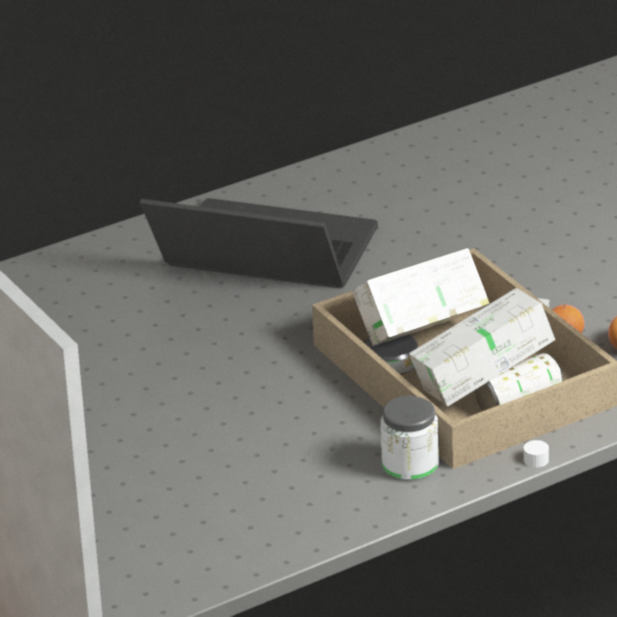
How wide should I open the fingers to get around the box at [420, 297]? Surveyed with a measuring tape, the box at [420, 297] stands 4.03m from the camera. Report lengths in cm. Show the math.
Distance from the camera ≈ 403.0 cm (given)
Edges: (410, 267), (430, 326)
Size in the image = √((430 − 410)² + (326 − 267)²) = 62 px
Focal length ≈ 3070 px
Actual size = distance from the camera × size in the image / focal length = 403.0 × 62 / 3070 = 8.1 cm
